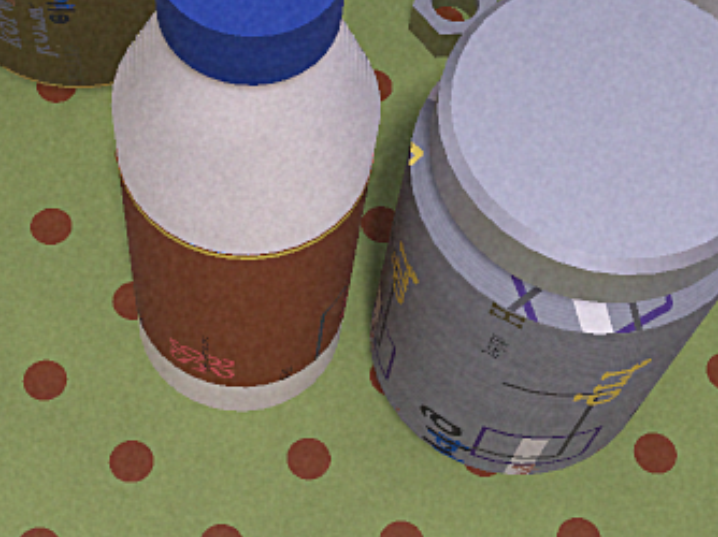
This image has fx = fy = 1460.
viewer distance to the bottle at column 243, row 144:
24 centimetres
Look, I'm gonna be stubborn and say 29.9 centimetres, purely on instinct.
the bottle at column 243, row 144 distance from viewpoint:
24 centimetres
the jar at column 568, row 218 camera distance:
24.2 centimetres
